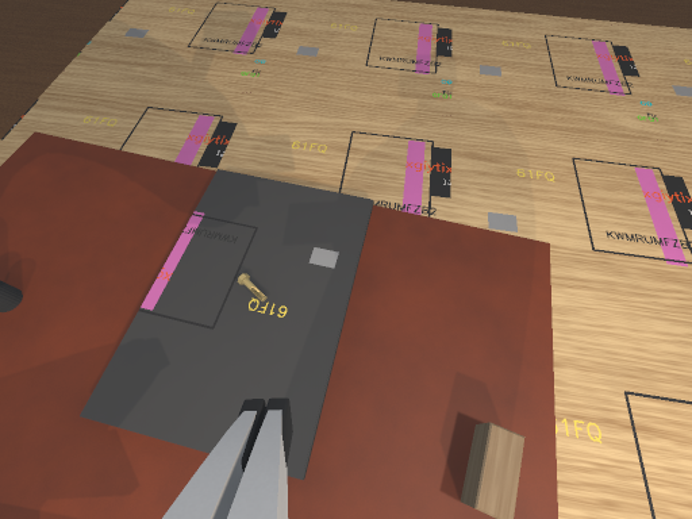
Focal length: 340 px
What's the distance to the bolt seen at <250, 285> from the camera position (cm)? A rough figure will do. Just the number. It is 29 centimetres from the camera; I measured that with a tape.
29
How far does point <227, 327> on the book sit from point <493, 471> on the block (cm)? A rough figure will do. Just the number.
22
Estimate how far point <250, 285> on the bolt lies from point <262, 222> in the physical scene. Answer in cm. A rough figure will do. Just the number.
7
